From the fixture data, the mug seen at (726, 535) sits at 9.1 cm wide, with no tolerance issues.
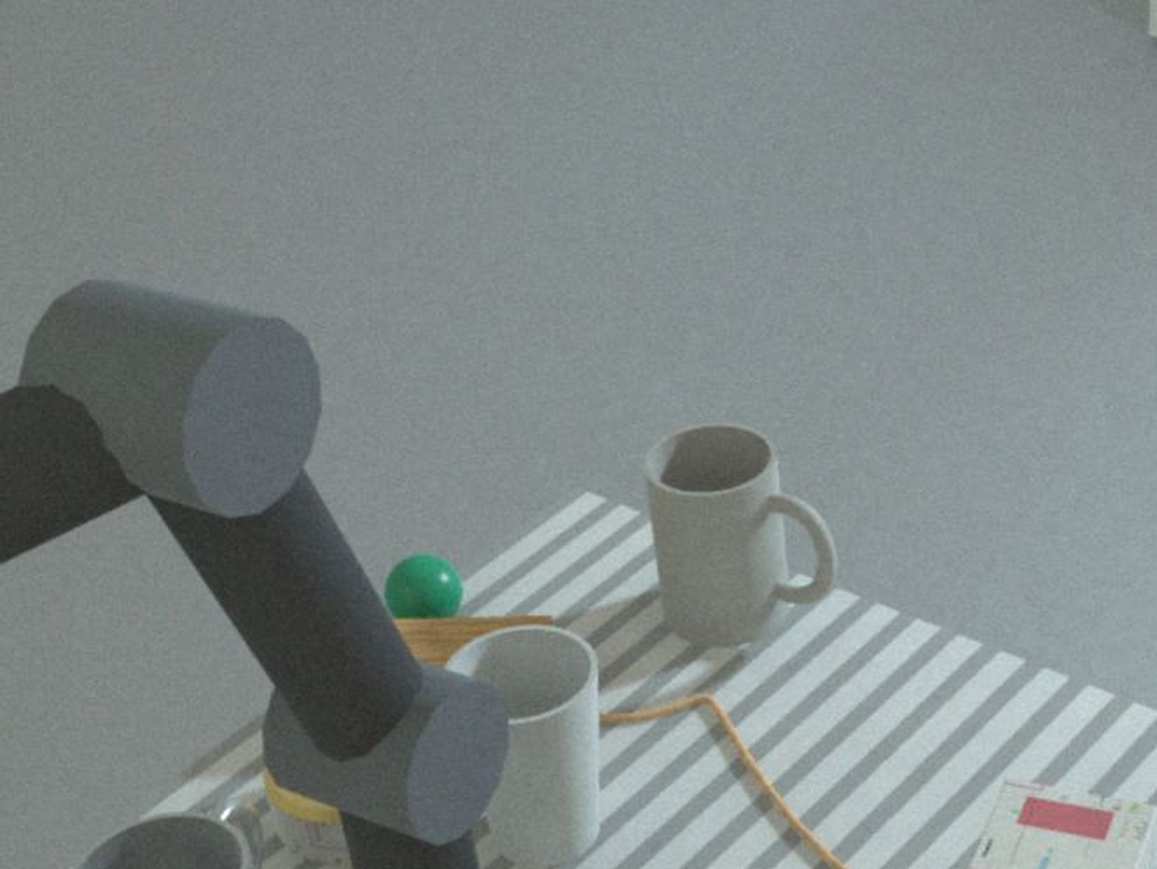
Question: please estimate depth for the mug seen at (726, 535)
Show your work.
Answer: Actual size = 9.1 cm (from the question)
Opposite edges: (653, 543), (821, 521)
Apparent size = √((821 − 653)² + (543 − 521)²) = 169 px
Focal length ≈ 2240 px
Distance = focal length × actual size / apparent size = 2240 × 9.1 / 169 = 120.6 cm
